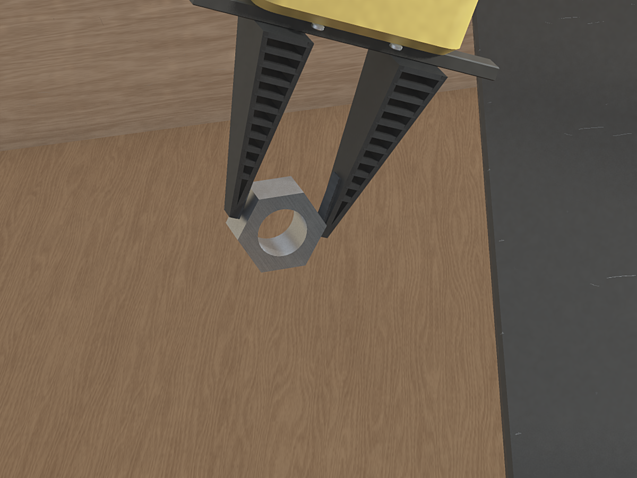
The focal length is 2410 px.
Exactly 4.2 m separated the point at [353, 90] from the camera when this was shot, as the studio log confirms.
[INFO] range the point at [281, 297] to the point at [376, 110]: 2.275 m.
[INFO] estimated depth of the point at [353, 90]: 4.2 m.
